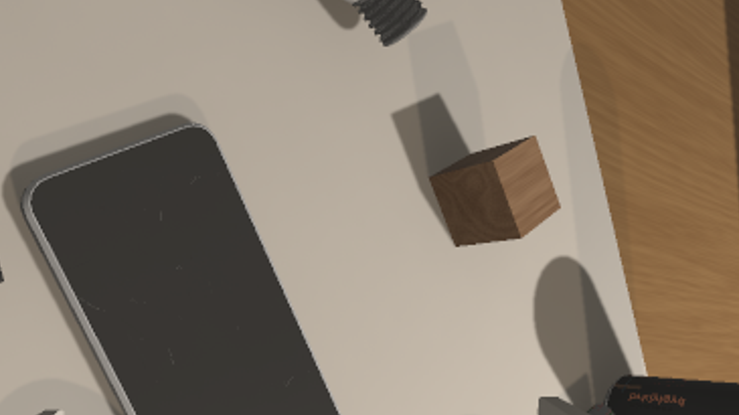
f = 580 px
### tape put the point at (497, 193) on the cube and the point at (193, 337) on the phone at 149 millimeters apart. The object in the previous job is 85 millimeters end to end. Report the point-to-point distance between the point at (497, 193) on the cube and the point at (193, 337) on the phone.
You said it's 149 millimeters.

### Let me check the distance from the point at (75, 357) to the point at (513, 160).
It comes to 199 millimeters.

